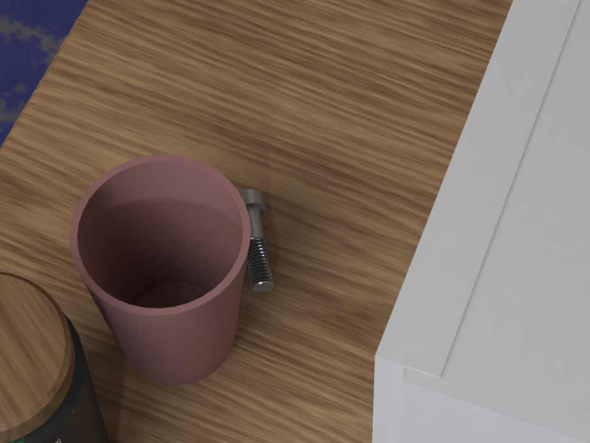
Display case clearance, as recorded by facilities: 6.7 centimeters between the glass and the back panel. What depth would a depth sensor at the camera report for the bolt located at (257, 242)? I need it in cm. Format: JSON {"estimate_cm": 86.2}
